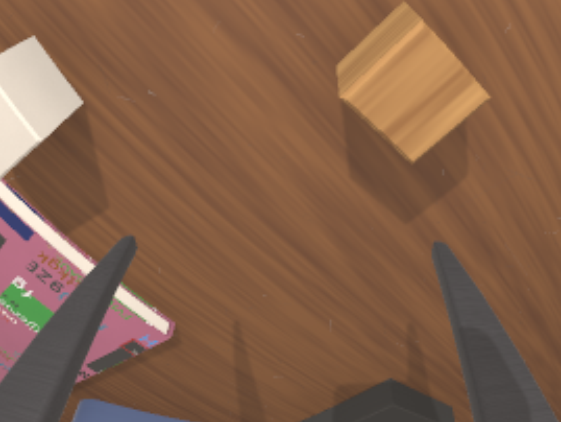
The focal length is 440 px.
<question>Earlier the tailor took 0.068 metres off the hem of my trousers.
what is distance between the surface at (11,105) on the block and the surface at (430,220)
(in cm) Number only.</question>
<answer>17</answer>
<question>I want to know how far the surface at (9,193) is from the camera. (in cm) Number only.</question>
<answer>19.2</answer>
